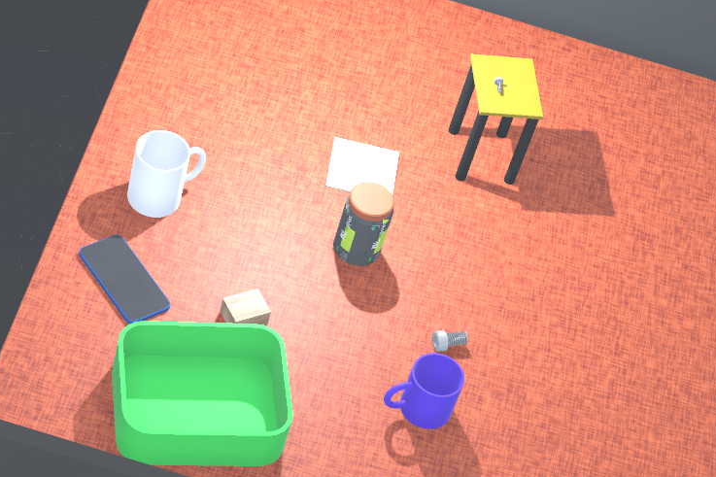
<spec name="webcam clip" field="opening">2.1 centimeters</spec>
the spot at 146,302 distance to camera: 317 centimeters
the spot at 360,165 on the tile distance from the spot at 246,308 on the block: 38 centimeters
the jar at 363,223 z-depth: 323 centimeters
